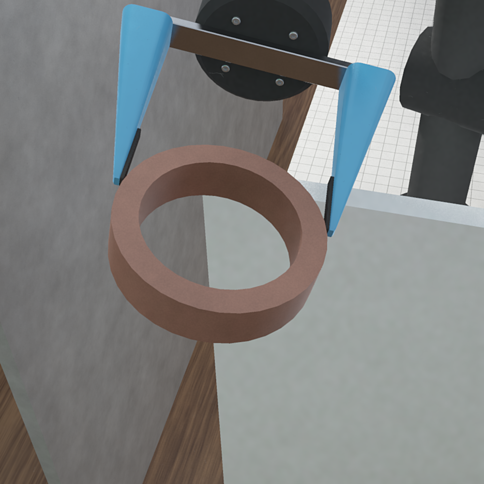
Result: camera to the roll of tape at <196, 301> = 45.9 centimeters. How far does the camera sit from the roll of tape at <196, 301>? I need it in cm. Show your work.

Distance from the camera = 45.9 cm (from the question)
So the depth is 45.9 cm.
